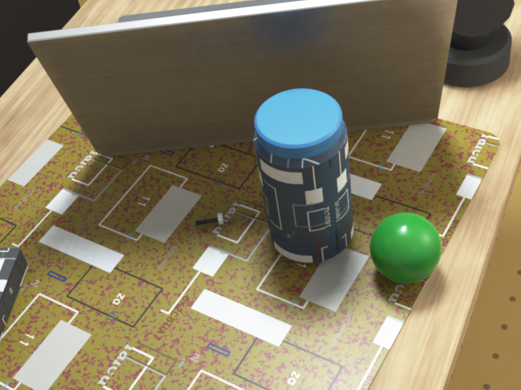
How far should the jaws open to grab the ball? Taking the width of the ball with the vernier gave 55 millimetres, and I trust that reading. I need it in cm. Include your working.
Real size = 5.5 cm (given)
No estimate is needed, so the answer is 5.5 cm.
